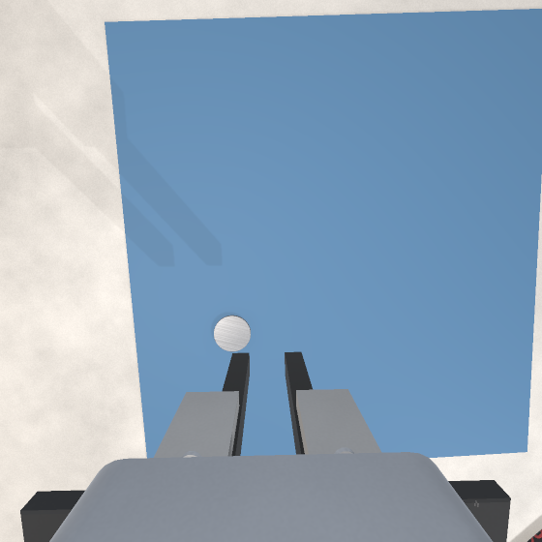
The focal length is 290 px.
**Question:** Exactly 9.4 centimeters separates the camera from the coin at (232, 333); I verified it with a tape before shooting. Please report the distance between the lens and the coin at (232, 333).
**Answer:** 9.4 centimeters.

